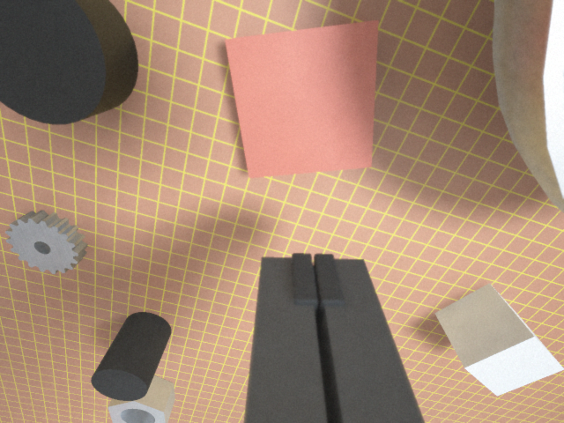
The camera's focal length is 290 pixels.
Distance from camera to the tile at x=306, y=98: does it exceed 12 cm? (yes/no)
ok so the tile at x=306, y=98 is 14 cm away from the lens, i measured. Yes
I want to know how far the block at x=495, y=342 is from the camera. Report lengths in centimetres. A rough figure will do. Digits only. 18
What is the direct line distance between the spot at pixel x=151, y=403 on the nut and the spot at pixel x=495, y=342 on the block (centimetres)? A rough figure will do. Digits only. 28
